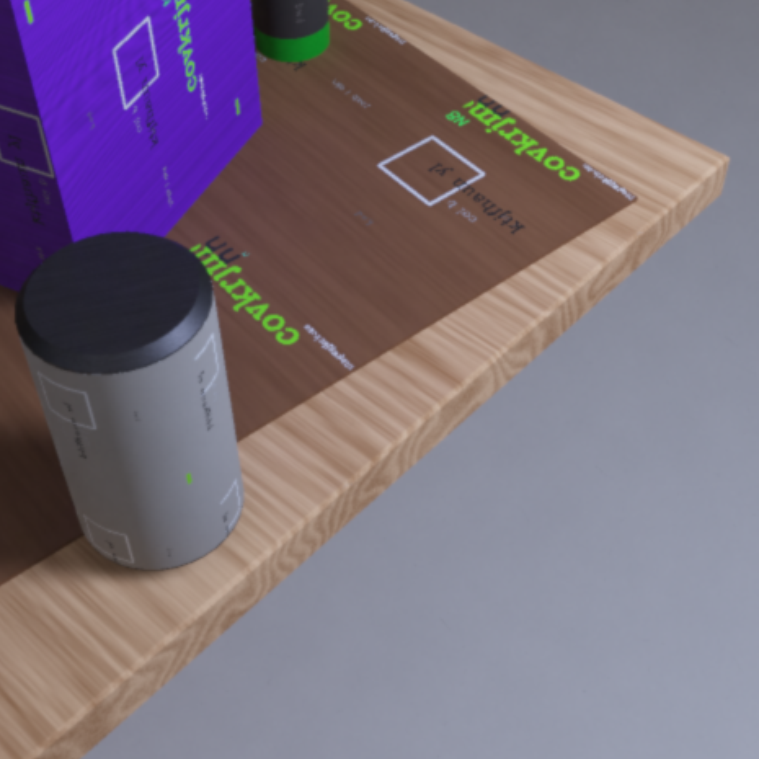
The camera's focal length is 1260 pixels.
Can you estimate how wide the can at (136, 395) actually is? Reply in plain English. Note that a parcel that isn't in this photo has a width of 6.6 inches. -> Close to 2.5 inches.
